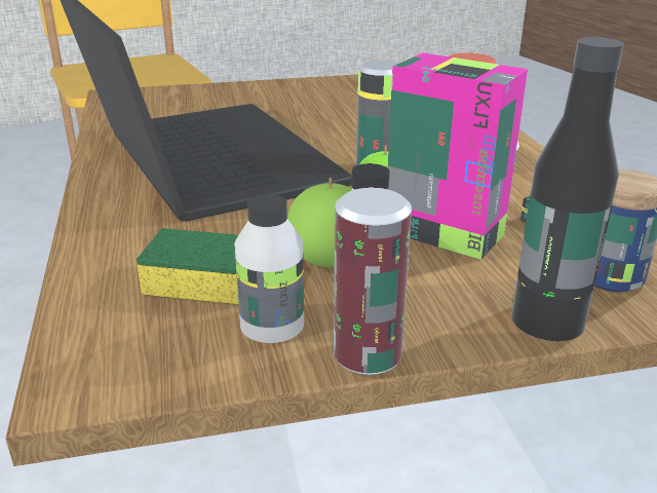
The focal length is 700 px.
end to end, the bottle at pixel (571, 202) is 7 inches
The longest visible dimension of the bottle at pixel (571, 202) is 7 inches.
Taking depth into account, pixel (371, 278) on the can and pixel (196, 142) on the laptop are 15 inches apart.
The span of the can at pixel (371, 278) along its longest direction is 4 inches.
